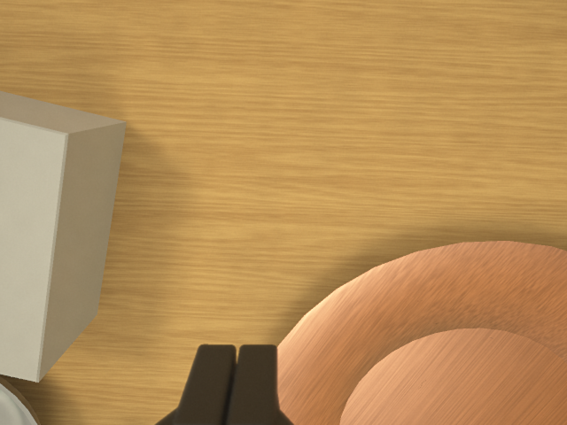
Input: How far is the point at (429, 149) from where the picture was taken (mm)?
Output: 243
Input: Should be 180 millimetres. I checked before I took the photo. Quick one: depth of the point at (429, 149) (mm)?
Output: 180
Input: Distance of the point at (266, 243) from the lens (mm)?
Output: 191
